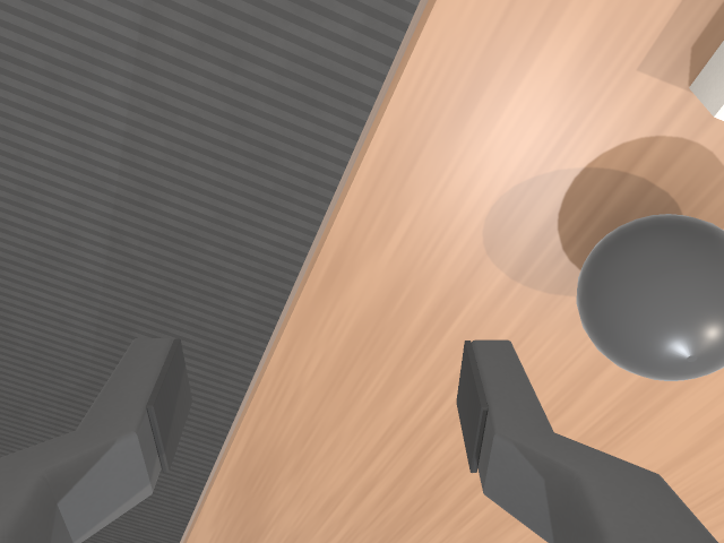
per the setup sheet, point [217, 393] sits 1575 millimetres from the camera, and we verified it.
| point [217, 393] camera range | 1575 millimetres. |
